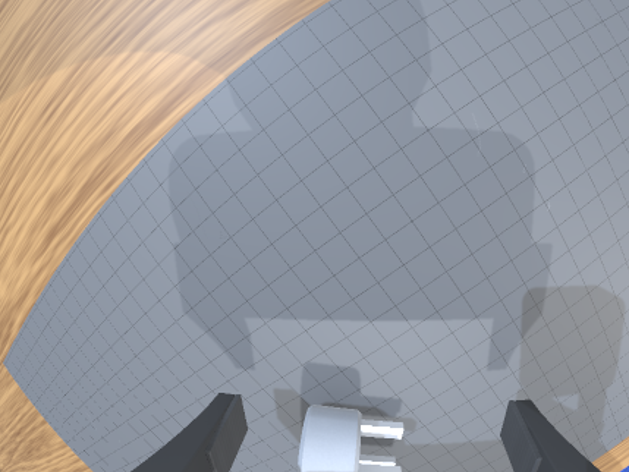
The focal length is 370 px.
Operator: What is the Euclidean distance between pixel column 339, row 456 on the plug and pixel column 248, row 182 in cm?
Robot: 10.6
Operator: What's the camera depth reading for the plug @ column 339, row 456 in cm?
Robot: 11.5
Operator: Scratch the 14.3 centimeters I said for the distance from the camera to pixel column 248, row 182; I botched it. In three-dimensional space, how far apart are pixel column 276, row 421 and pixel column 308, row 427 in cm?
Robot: 4
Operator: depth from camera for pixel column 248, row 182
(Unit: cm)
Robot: 13.5
